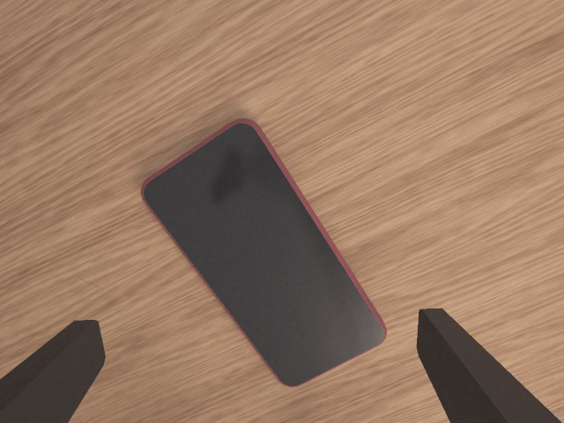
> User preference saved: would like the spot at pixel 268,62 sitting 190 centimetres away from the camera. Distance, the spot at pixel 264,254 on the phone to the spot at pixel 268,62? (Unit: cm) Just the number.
9.4
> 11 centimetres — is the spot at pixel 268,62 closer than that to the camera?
nope
